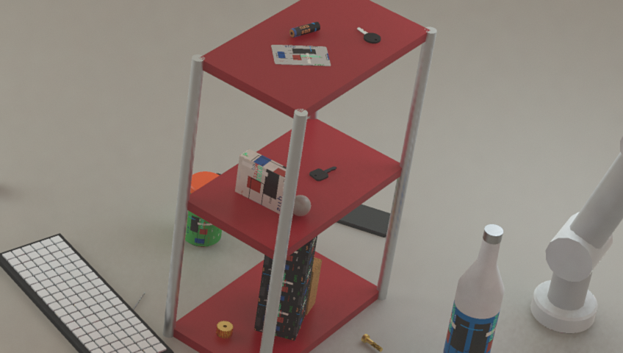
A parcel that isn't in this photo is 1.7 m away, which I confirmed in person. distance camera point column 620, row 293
about 3.53 m

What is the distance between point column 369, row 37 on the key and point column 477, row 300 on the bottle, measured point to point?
about 0.46 m

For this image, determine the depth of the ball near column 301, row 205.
about 3.11 m

